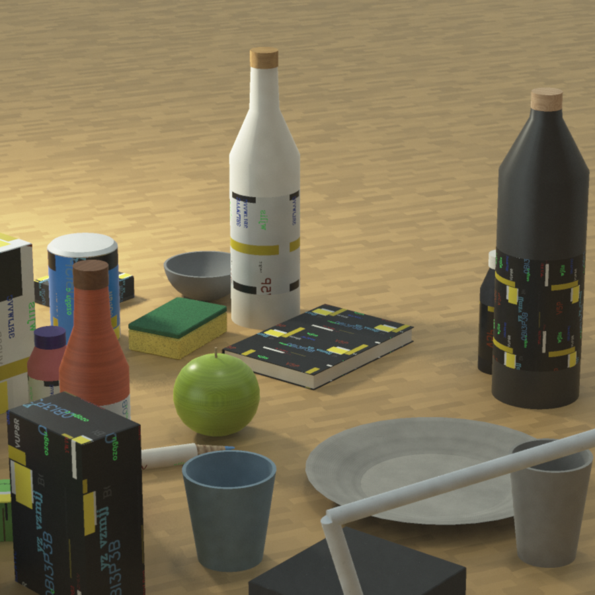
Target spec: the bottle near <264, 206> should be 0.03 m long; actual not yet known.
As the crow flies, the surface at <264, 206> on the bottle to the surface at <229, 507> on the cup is 0.59 m.
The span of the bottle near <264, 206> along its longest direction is 0.31 m.
